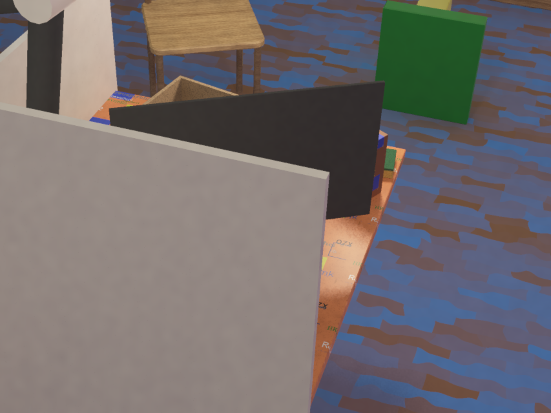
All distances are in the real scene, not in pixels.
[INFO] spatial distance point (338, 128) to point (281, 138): 0.12 metres
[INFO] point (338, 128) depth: 2 metres
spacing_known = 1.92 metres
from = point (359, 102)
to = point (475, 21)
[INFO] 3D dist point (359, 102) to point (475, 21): 1.92 metres
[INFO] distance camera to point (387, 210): 3.5 metres
